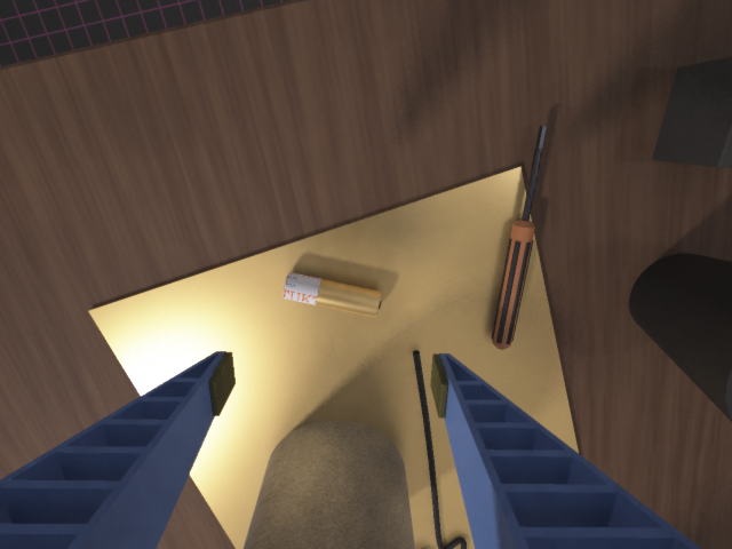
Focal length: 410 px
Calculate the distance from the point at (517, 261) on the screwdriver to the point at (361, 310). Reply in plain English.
Somewhere around 3.3 inches.
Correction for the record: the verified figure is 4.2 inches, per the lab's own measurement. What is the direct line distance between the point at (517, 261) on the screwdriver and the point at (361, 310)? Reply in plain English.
4.2 inches, as you mentioned.
